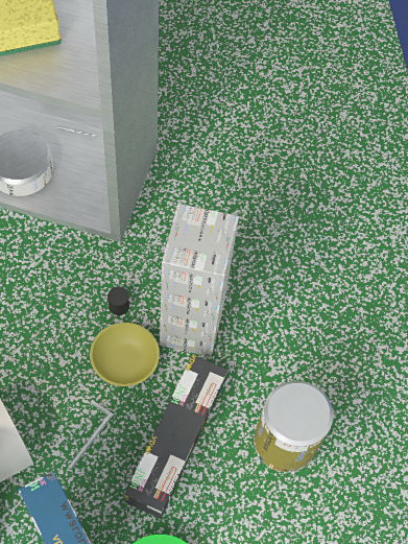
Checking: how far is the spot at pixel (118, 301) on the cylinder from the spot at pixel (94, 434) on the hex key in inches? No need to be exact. 7 in
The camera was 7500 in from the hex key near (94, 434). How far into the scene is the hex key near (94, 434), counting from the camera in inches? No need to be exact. 7500 in can't be right. It looks like about 41 in.
